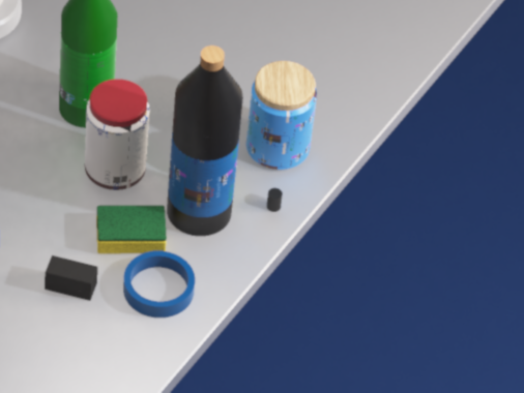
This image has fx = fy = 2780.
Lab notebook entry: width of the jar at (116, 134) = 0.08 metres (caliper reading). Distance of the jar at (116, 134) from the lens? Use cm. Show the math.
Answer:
Actual size ≈ 8.0 cm (from the question)
Endpoints: (86, 133), (147, 135)
Apparent size = √((147 - 86)² + (135 - 133)²) = 61 px
Distance from the camera = focal length · actual size / apparent size = 2780 · 8.0 / 61 = 364.6 cm
